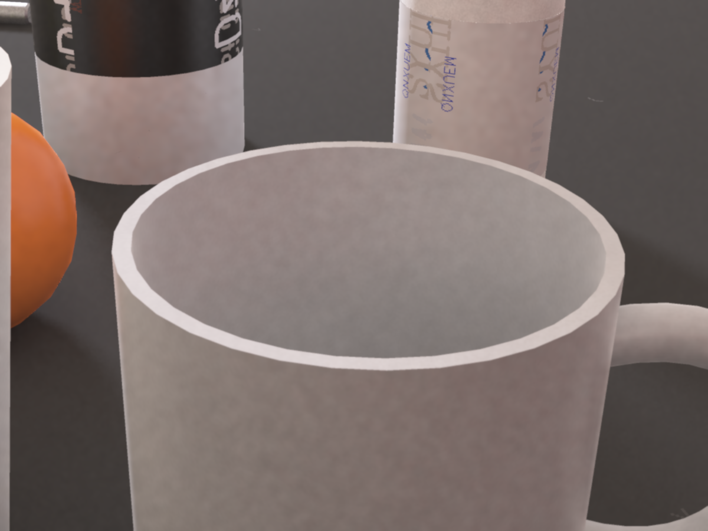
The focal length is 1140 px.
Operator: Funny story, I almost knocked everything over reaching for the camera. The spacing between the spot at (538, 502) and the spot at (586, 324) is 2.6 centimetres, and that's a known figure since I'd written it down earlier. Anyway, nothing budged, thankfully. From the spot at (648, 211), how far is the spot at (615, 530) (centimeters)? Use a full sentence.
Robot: A straight line from the spot at (648, 211) to the spot at (615, 530) would be 17.9 centimetres long.
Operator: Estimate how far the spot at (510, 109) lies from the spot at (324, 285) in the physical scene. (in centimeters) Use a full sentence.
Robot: The 3D distance between the spot at (324, 285) and the spot at (510, 109) comes to 12.8 centimetres.
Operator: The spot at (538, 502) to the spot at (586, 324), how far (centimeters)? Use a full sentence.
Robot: From the spot at (538, 502) to the spot at (586, 324) it is 2.6 centimetres.
